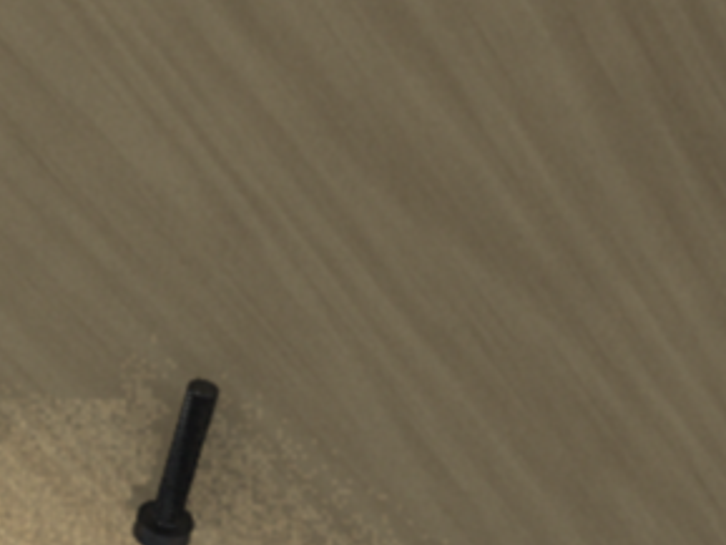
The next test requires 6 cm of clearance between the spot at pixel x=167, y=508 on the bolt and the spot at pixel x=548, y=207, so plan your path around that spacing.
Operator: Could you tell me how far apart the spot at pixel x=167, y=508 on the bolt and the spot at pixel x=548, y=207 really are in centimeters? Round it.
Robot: Approximately 7 cm.
